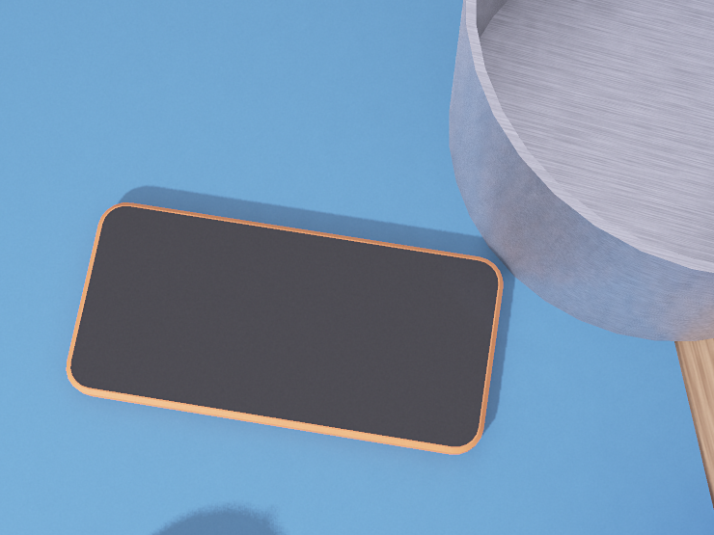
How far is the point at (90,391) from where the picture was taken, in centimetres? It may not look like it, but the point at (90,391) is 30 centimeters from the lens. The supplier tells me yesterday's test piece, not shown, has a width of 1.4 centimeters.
30
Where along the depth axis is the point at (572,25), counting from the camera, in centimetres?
33.3
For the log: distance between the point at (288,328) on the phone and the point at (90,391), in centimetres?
5.7
